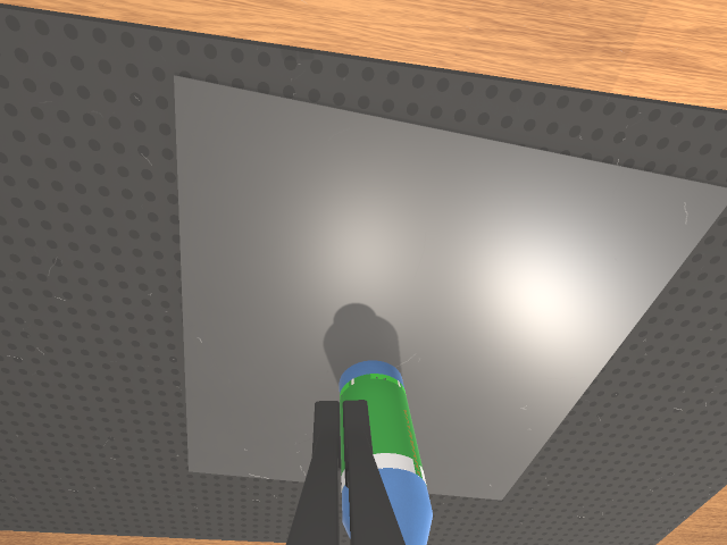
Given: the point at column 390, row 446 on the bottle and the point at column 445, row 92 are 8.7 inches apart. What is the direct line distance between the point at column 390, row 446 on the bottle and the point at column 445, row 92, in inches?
8.7 inches.
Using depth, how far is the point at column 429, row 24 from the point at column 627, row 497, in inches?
About 35.1 inches.
